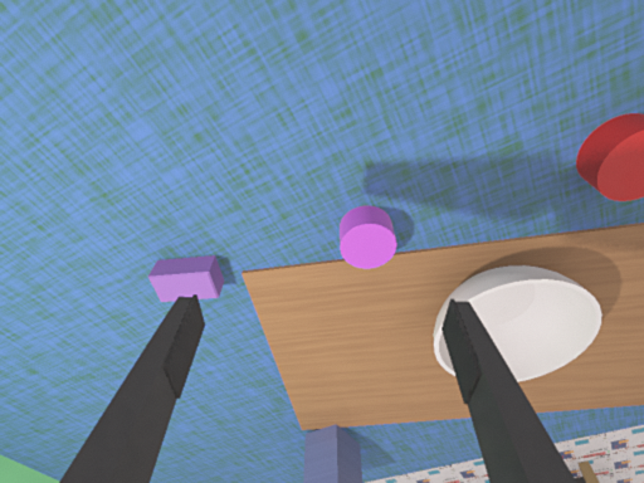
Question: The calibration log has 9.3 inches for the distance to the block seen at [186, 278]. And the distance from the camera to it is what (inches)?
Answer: 9.3

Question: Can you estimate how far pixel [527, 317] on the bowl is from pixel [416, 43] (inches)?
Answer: 8

